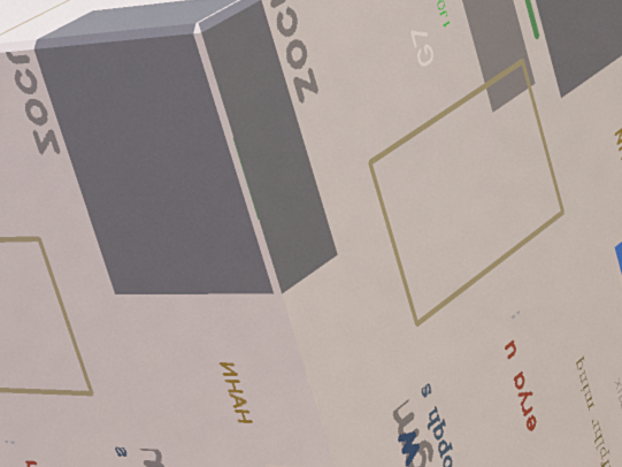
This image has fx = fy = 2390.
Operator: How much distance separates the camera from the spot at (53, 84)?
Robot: Approx. 248 millimeters.
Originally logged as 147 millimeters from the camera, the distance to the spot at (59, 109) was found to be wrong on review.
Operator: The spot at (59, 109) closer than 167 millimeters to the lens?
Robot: No.
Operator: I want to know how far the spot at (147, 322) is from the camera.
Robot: Approx. 255 millimeters.
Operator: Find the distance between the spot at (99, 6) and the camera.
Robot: Approx. 256 millimeters.
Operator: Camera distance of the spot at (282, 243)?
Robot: Approx. 241 millimeters.
